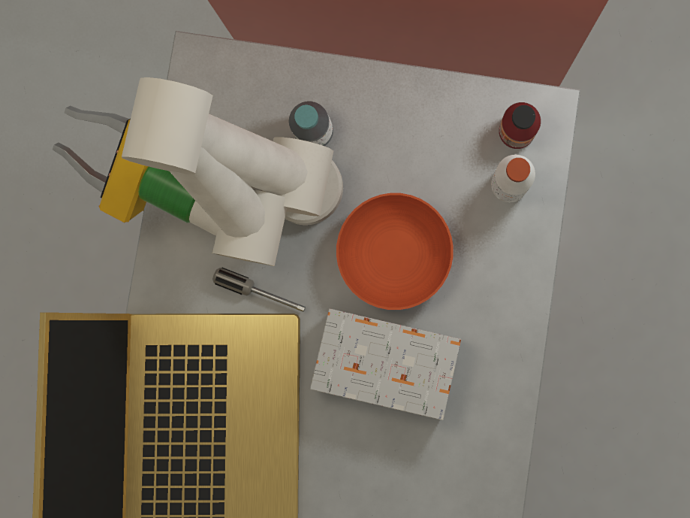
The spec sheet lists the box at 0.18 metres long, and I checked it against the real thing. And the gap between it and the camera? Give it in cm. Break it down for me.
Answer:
True size = 18.0 cm (as stated)
Opposite edges: (320, 348), (451, 379)
Size in the image = sqrt((451 - 320)^2 + (379 - 348)^2) = 135 px
Focal length ≈ 1120 px
Depth = focal length * true size / size in the image = 1120 * 18.0 / 135 = 149.3 cm
